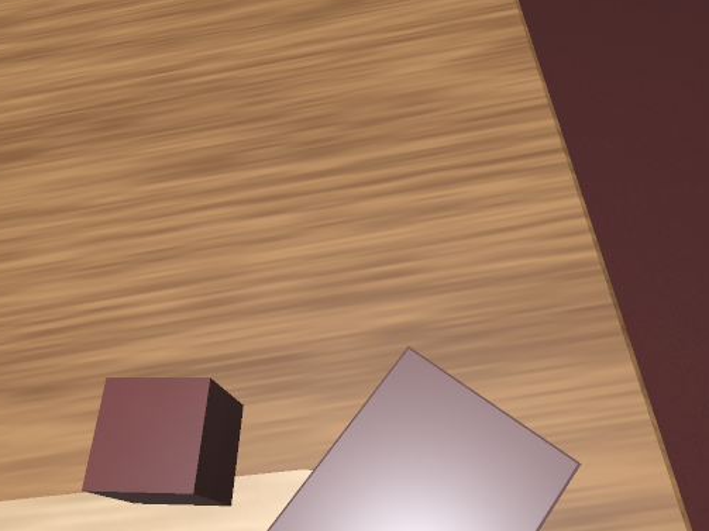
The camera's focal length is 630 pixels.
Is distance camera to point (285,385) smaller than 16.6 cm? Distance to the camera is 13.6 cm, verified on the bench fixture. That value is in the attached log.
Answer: yes
